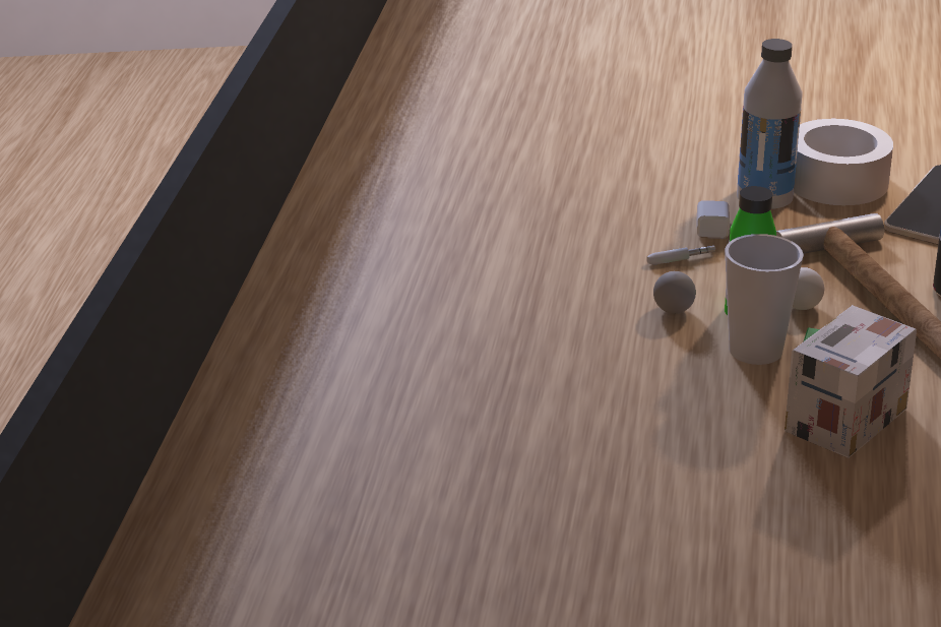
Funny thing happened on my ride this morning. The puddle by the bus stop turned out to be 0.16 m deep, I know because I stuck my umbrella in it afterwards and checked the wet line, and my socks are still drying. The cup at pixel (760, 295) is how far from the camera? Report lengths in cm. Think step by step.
Physical size ≈ 11.7 cm
Edges: (763, 234), (763, 364)
Size in pixels = 364 - 234 = 130 px
Focal length ≈ 2010 px
Distance = focal length × physical size / size in pixels = 2010 × 11.7 / 130 = 180.9 cm
